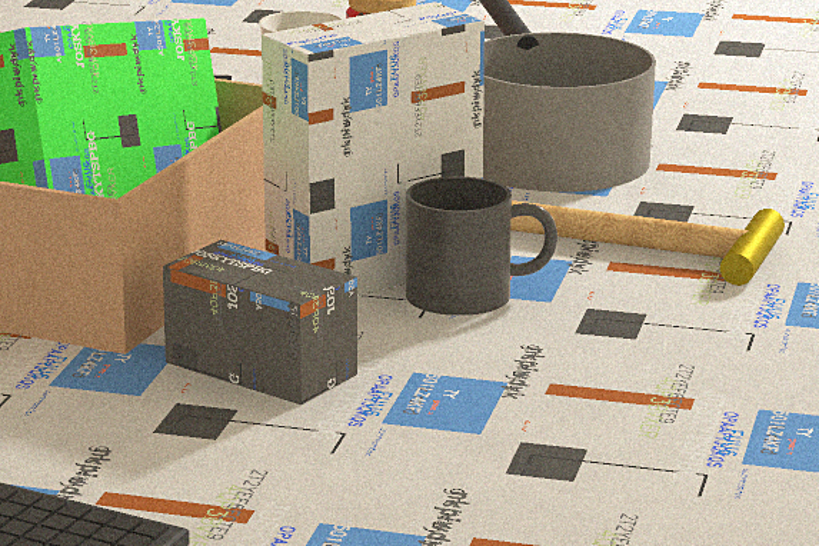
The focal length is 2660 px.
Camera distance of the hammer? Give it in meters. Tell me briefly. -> Roughly 2.14 meters from the viewpoint.
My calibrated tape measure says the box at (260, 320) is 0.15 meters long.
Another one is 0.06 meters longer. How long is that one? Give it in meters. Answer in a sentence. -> That would be 0.21 meters.
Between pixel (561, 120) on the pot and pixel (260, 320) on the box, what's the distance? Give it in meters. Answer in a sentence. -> It comes to 0.5 meters.
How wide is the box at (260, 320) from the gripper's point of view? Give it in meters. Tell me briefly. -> 0.1 meters
